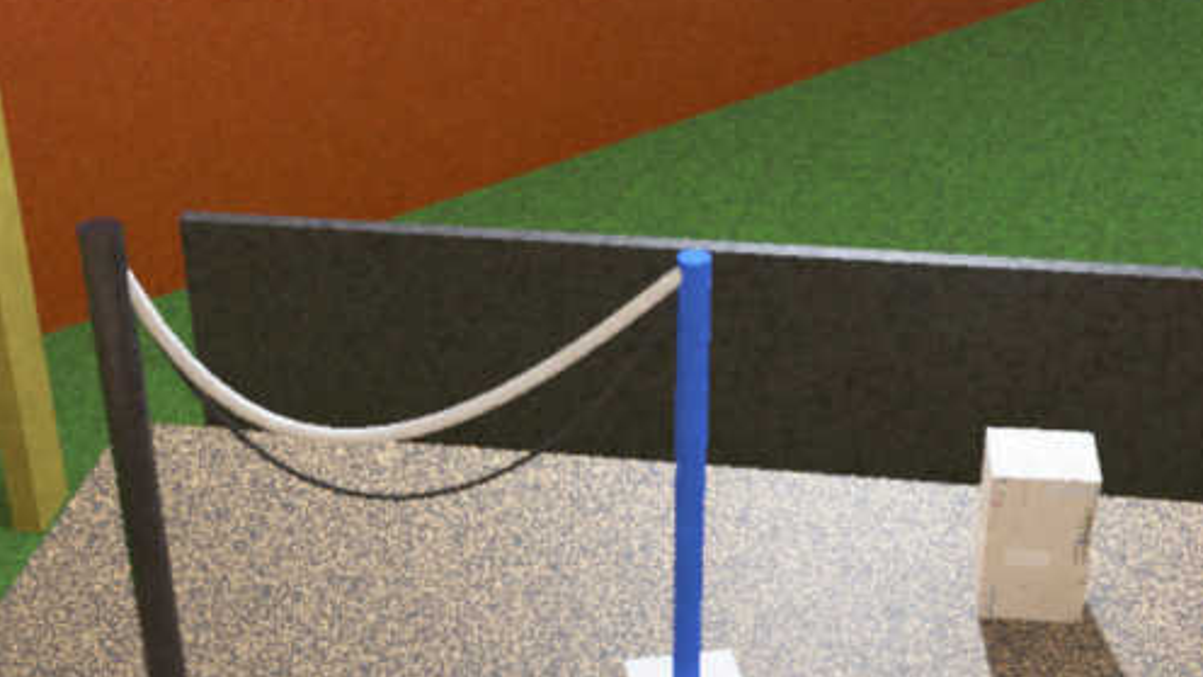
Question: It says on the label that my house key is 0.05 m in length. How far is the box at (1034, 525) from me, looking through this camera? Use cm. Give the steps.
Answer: Physical span ≈ 14.3 cm
Endpoints: (1026, 619), (1046, 433)
Span in pixels = sqrt((1046 - 1026)^2 + (619 - 433)^2) = 187 px
Focal length ≈ 1970 px
Depth = focal length * physical span / span in pixels = 1970 * 14.3 / 187 = 150.6 cm
